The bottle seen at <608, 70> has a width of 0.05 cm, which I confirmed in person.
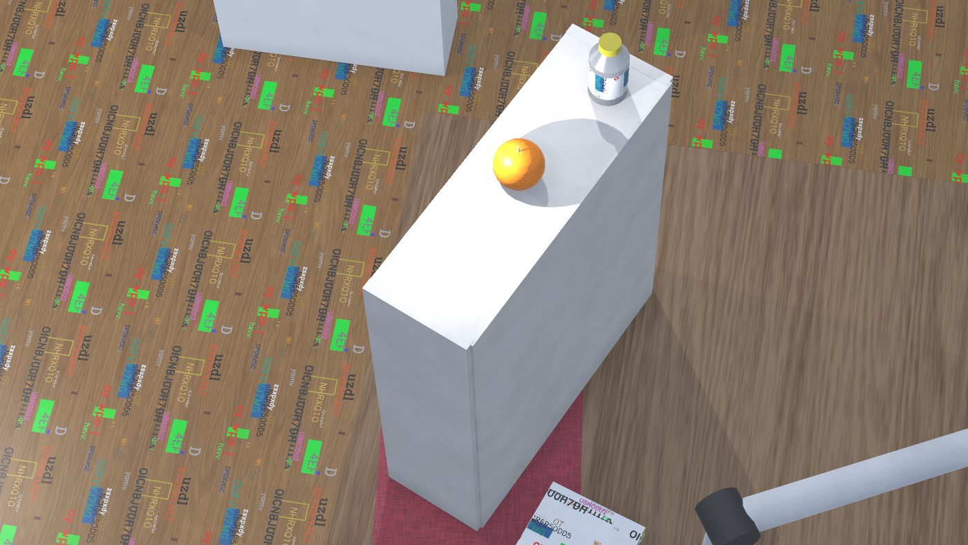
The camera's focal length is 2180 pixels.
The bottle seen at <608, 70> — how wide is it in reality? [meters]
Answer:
About 0.05 meters, going by the photo. Is 0.05 cm a typo?
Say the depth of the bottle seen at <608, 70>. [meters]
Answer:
2.87 meters
